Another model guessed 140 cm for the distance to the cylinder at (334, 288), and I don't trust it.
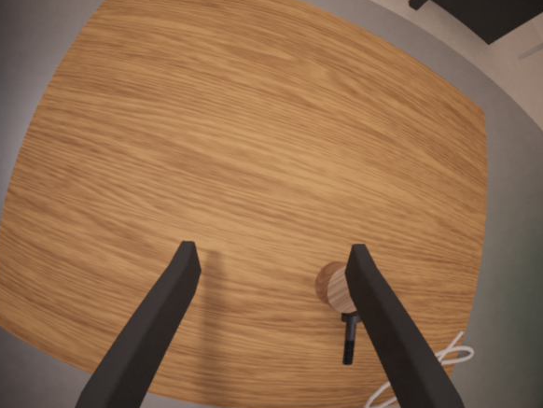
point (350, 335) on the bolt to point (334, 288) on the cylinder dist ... 4.4 cm
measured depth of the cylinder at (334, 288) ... 15.6 cm
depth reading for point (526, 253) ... 25.5 cm
